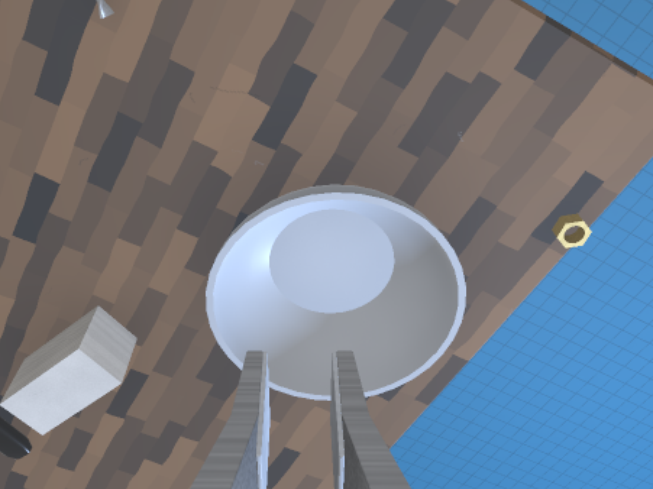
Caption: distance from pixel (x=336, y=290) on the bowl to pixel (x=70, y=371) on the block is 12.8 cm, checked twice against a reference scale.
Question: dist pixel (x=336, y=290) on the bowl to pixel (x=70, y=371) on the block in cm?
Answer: 12.8

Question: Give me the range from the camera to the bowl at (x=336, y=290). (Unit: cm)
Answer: 29.5

